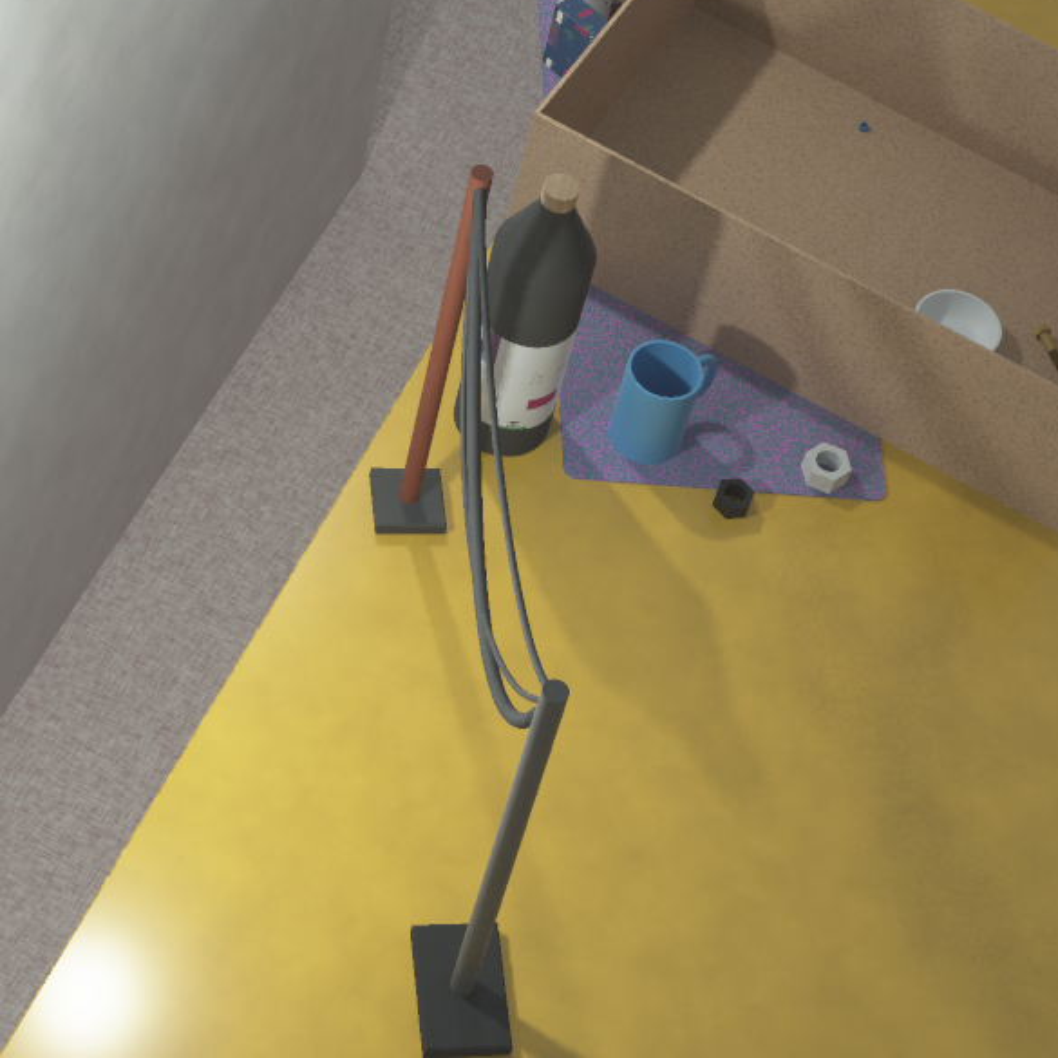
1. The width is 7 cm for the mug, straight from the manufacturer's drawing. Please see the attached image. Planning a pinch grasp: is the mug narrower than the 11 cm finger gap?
yes
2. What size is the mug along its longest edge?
The span of the mug along its longest direction is 12 cm.
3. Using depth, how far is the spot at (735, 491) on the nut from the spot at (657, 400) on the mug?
In the real scene, the spot at (735, 491) on the nut and the spot at (657, 400) on the mug are separated by 13 cm, point to point.
